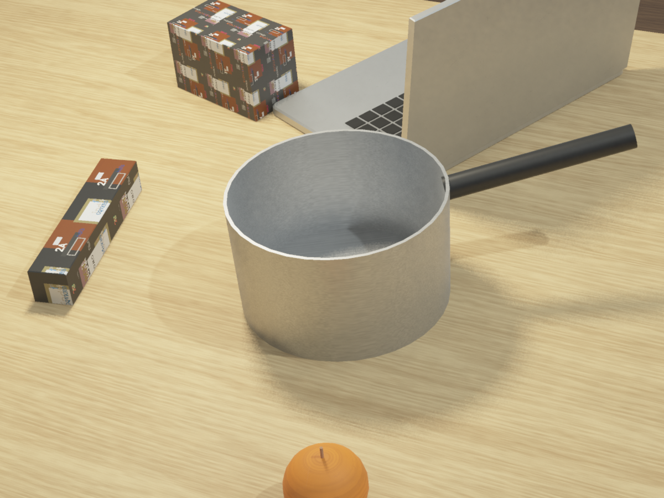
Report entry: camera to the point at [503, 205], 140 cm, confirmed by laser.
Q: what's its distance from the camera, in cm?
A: The answer is 140 cm.
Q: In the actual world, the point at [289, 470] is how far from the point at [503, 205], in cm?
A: Straight line: 43.4 cm.
